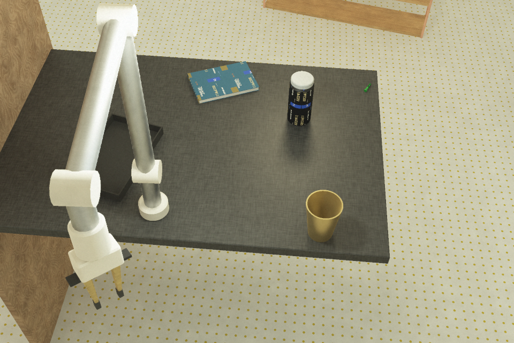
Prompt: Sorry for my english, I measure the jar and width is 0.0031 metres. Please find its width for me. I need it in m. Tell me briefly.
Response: Roughly 0.06 metres. The 0.0031 metres figure must have the wrong number or unit.

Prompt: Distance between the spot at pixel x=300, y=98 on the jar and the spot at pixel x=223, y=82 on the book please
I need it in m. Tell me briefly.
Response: Roughly 0.29 metres.

